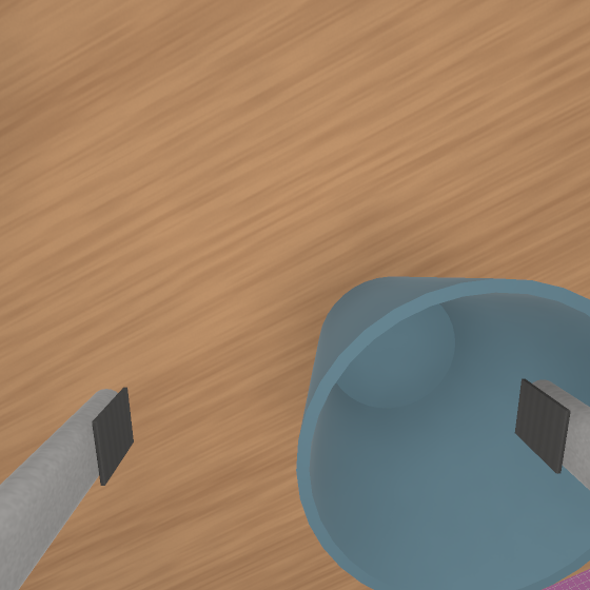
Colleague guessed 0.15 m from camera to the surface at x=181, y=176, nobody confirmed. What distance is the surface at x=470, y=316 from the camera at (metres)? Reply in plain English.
Somewhere near 0.141 m.
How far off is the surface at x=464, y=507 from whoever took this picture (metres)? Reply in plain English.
That's 0.121 m.
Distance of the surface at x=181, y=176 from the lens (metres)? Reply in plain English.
That's 0.146 m.
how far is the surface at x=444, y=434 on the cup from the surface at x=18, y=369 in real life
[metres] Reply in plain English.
Around 0.174 m, point to point.
